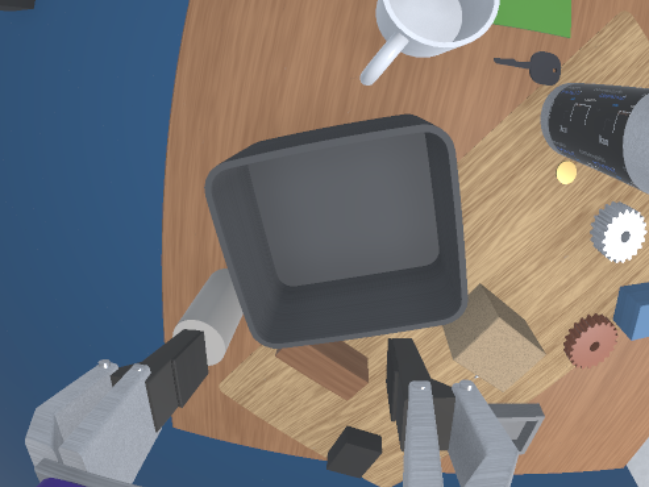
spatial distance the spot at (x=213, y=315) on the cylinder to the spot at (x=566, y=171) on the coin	30 centimetres.
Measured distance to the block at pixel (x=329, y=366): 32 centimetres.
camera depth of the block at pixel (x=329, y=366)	32 centimetres.
